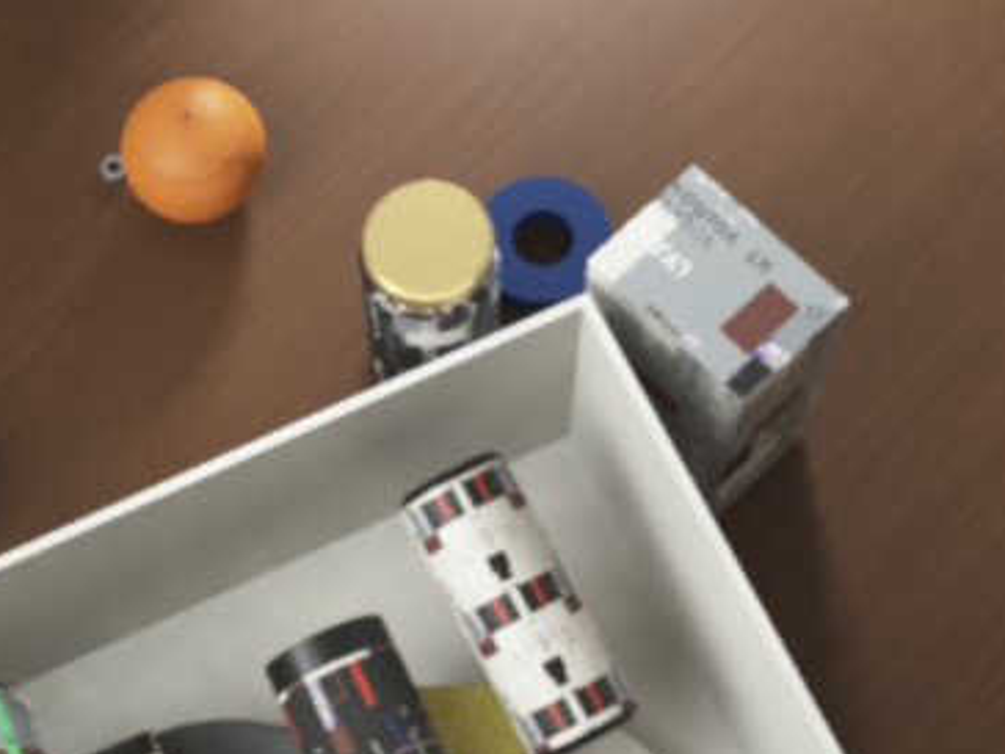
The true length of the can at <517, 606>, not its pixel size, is 132 millimetres.
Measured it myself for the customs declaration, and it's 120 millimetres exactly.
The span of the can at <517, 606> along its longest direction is 120 millimetres.
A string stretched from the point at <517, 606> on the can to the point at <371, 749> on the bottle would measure 83 millimetres.
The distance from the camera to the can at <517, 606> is 963 millimetres.
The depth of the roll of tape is 1134 millimetres.
